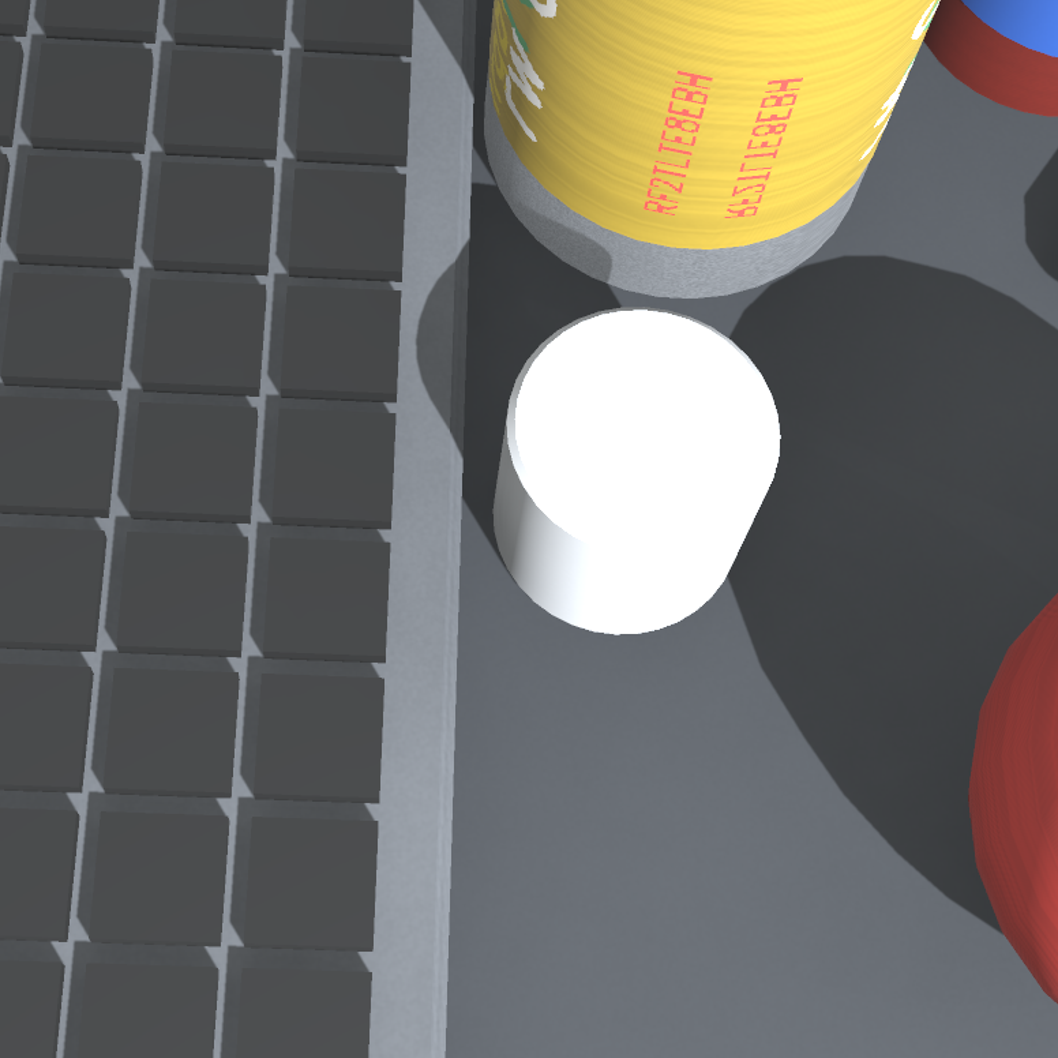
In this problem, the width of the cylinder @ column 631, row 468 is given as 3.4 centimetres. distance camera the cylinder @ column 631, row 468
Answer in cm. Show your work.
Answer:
True span ≈ 3.4 cm (your figure)
Endpoints: (507, 411), (749, 527)
Span in pixels = √((749 − 507)² + (527 − 411)²) = 268 px
Focal length ≈ 1990 px
Depth = focal length × true span ÷ span in pixels = 1990 × 3.4 ÷ 268 = 25.2 cm
